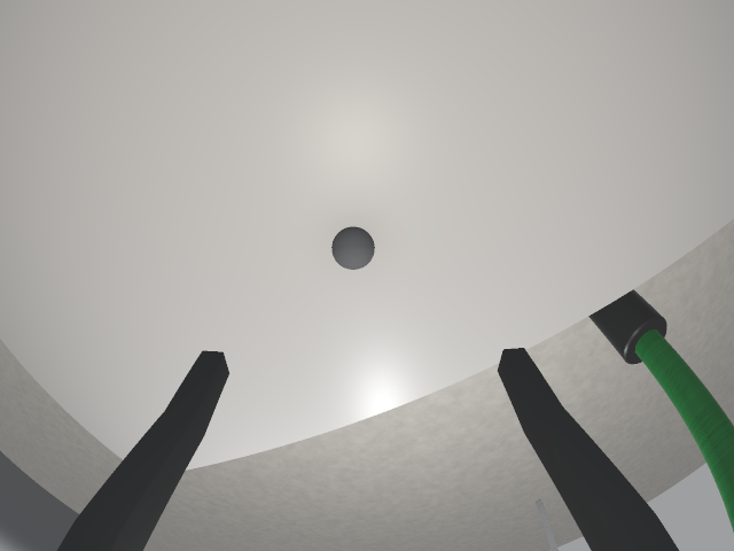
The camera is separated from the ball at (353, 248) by 30.7 cm.
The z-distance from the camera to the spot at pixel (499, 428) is 144.5 cm.
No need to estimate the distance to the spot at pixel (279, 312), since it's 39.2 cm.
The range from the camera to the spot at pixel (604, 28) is 24.2 cm.
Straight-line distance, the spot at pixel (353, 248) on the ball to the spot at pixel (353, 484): 178.6 cm.
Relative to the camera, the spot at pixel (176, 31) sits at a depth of 24.3 cm.
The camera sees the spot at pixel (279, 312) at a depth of 39.2 cm.
